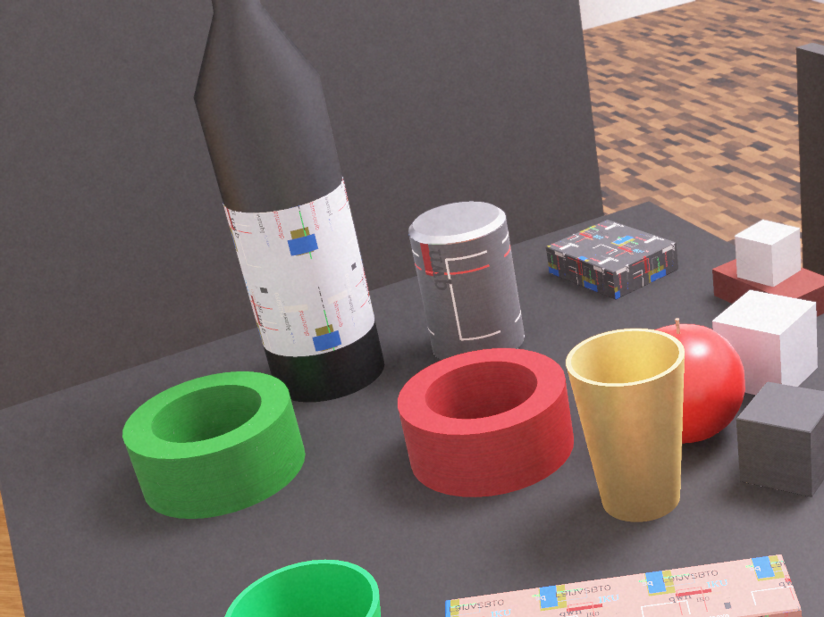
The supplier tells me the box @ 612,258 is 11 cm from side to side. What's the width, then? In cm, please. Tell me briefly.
11cm
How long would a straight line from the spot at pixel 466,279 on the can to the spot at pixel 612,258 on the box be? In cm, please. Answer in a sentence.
It comes to 18.8cm.
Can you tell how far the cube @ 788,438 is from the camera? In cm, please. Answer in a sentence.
The depth is 81.6cm.
